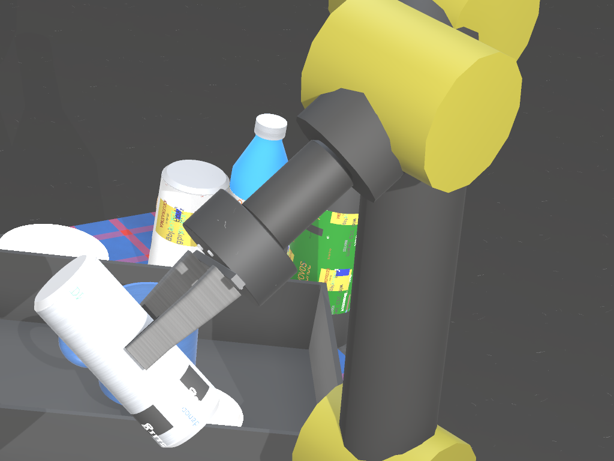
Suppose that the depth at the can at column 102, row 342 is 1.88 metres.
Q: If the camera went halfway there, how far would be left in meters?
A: 0.94 metres
